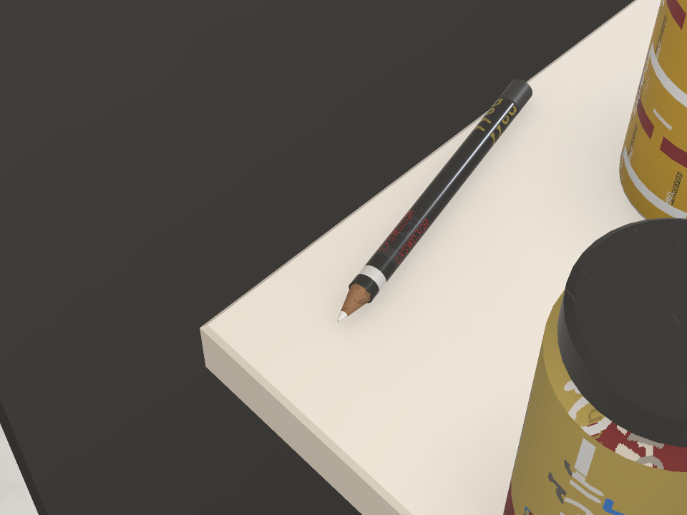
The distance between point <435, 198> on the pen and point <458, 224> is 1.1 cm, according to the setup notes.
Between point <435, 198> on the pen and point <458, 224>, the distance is 1.1 cm.
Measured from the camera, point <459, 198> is 38.9 cm away.
